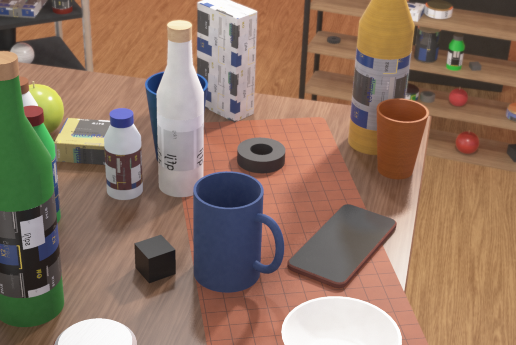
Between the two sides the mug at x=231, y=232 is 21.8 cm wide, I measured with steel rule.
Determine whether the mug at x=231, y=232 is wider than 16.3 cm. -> yes
